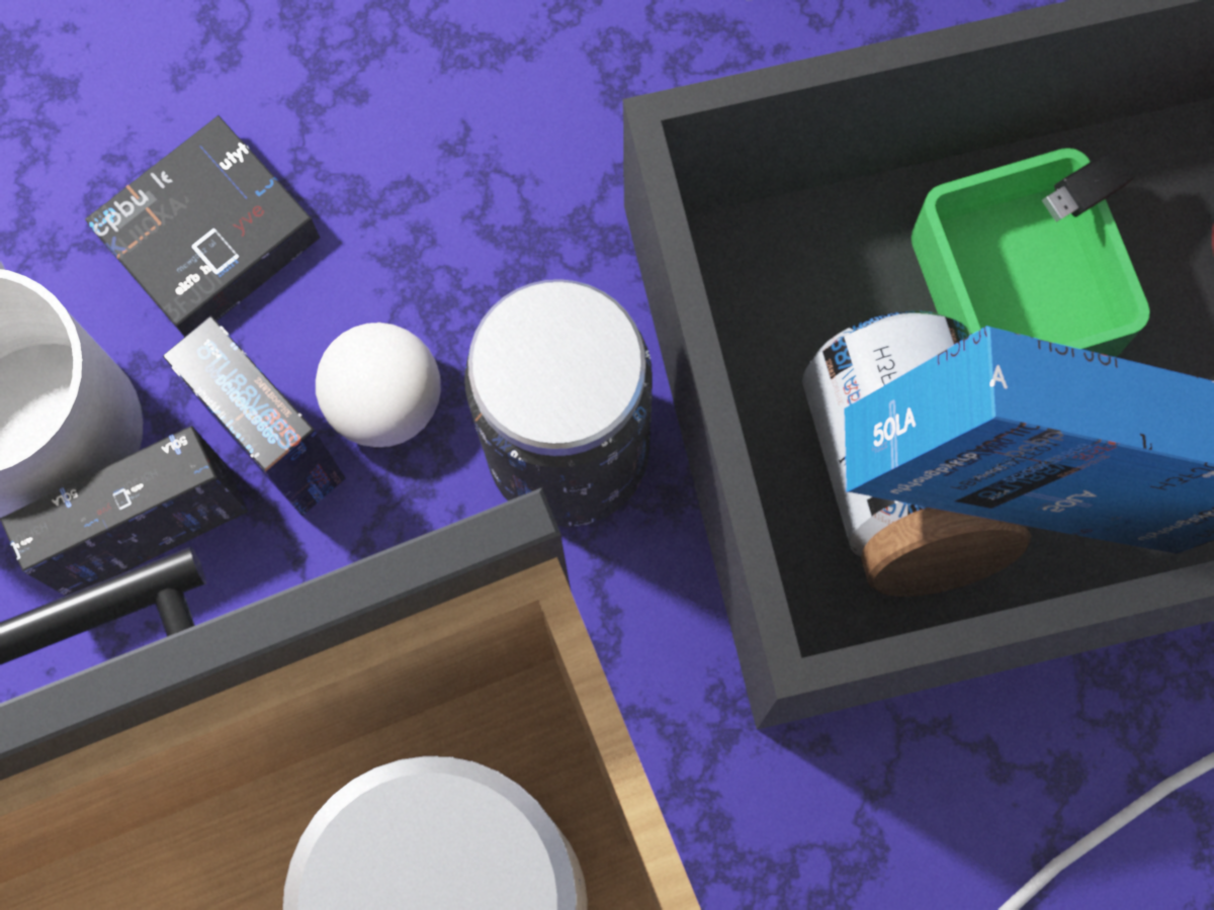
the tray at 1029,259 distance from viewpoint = 872 millimeters
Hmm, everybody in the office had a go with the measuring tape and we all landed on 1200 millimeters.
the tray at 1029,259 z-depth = 1200 millimeters
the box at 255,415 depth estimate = 1060 millimeters
